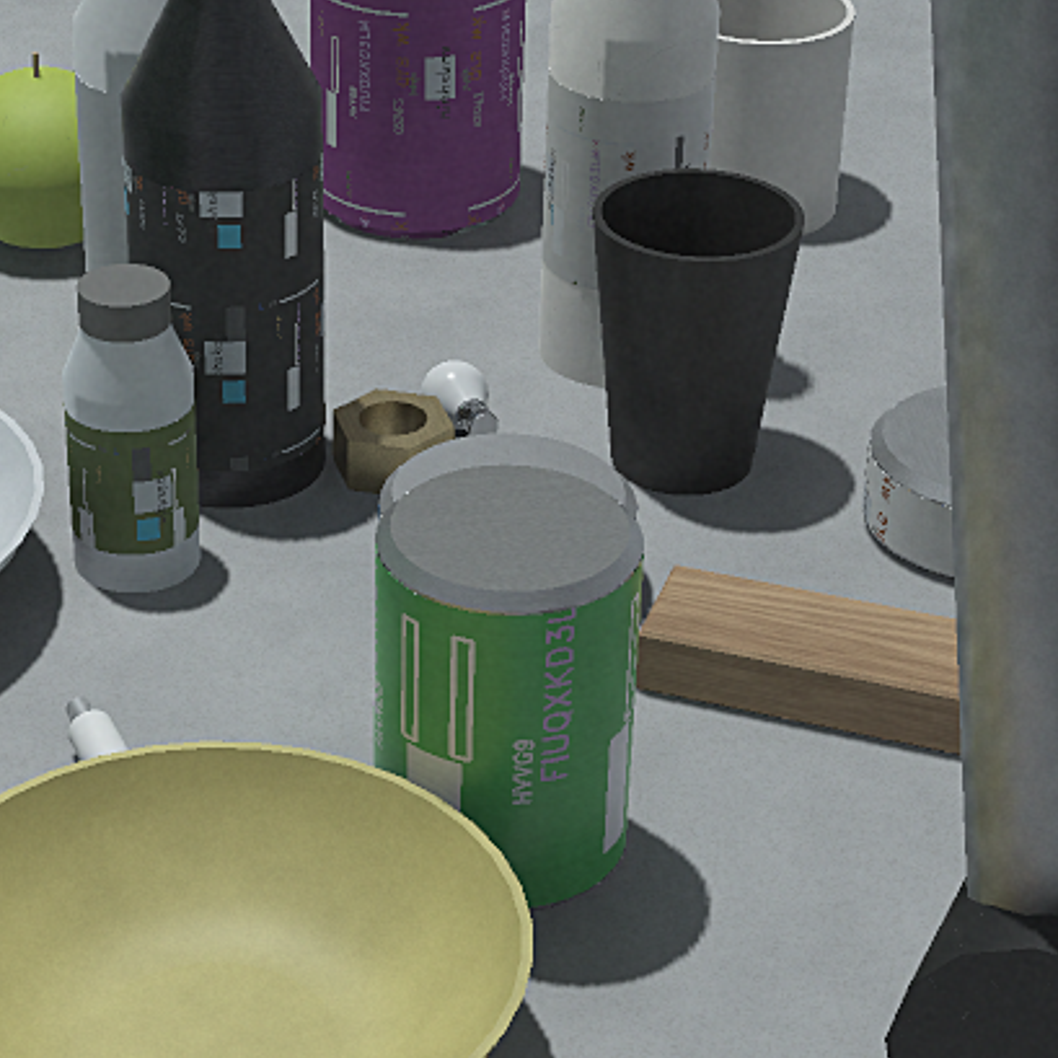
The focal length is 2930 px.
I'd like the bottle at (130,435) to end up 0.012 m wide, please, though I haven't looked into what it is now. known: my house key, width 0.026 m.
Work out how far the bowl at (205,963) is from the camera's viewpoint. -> The camera depth at the bowl at (205,963) is 0.815 m.
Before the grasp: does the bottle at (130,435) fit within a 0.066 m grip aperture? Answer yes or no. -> yes
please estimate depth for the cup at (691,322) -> The camera sees the cup at (691,322) at a depth of 0.983 m.
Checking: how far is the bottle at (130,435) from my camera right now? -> In camera coordinates, the bottle at (130,435) has a depth of 0.946 m.
